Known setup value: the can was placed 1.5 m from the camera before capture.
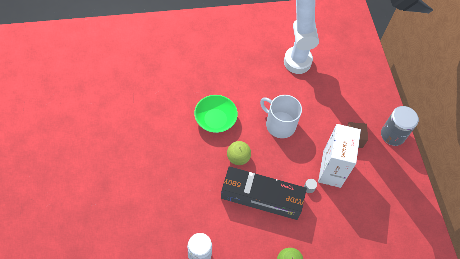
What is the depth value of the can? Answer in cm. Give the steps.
Distance = 150.0 cm (your figure)
Answer: 150.0 cm
